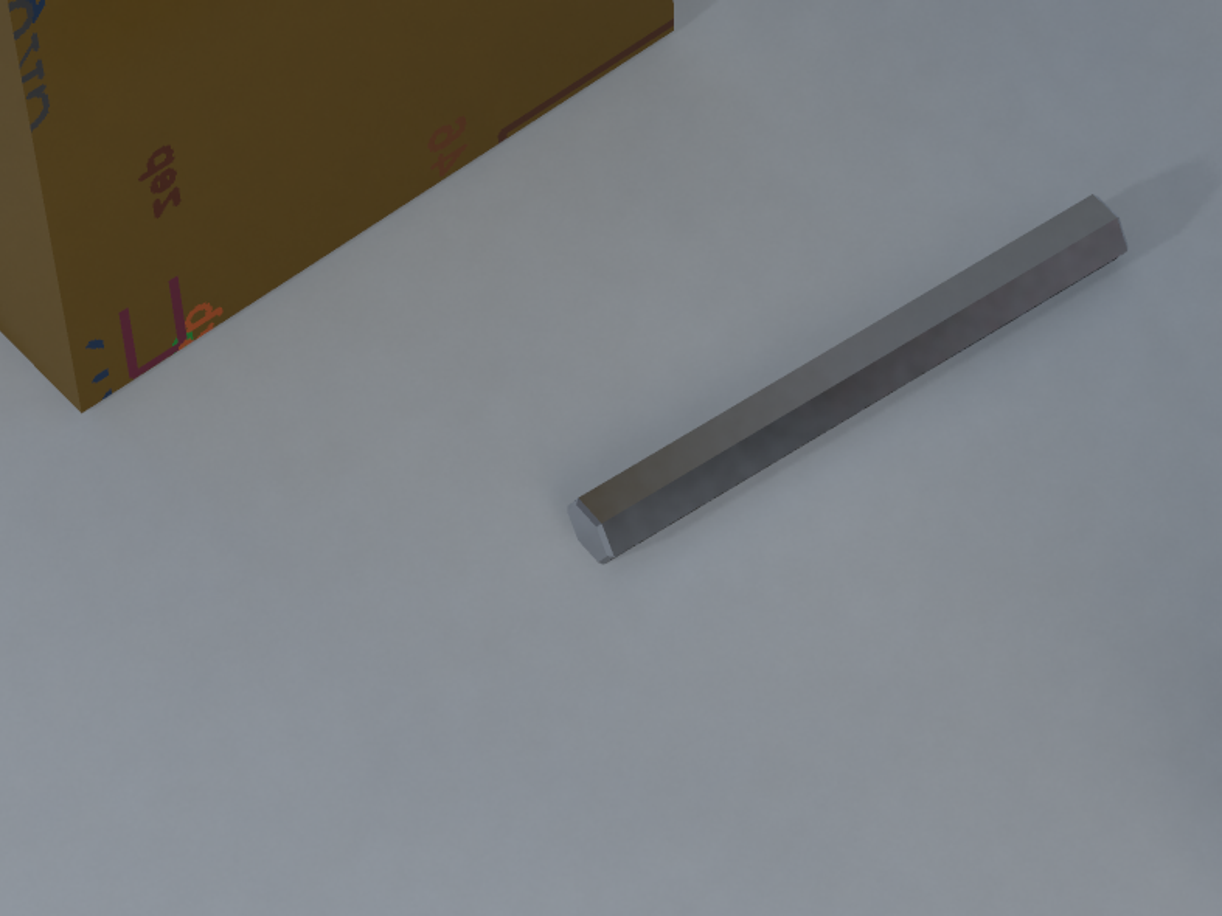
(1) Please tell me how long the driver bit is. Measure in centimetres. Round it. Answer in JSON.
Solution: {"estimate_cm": 8}
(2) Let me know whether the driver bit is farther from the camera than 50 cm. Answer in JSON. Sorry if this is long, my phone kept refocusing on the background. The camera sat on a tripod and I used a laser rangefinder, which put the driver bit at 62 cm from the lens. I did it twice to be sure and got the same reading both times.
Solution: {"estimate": true}
